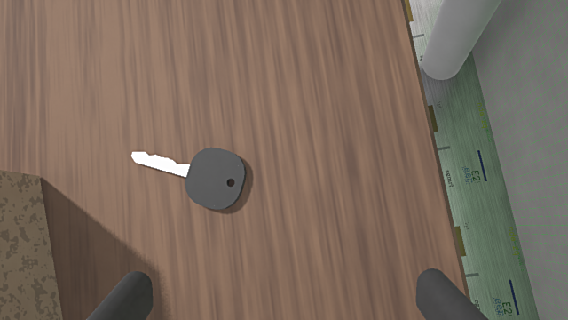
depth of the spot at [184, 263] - 0.181m
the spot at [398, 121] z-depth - 0.172m
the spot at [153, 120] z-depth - 0.197m
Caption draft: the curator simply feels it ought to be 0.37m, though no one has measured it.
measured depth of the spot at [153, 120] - 0.197m
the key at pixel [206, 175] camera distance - 0.183m
